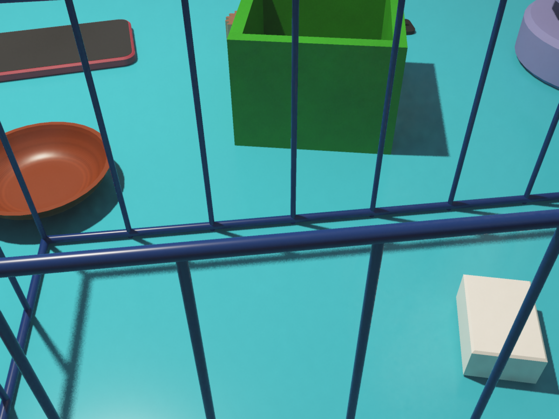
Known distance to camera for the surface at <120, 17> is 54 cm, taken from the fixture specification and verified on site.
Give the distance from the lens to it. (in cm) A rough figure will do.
The depth is 54 cm.
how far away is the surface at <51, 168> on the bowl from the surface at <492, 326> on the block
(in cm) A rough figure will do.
It comes to 28 cm.
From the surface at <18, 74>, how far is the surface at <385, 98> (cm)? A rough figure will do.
31 cm
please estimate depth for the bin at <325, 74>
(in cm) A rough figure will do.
The depth is 35 cm.
